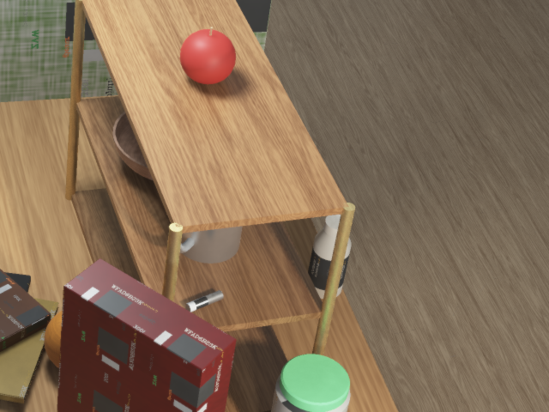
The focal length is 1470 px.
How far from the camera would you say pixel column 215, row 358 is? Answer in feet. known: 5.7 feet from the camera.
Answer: 5.7 feet
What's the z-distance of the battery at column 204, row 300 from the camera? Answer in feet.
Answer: 6.6 feet
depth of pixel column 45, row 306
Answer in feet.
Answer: 7.3 feet
